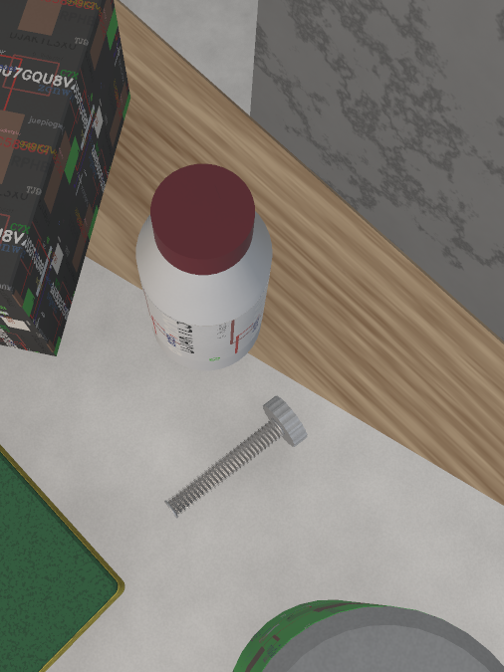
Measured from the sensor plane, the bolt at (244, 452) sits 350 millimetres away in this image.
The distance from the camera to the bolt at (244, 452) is 350 millimetres.
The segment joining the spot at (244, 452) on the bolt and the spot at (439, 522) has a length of 86 millimetres.
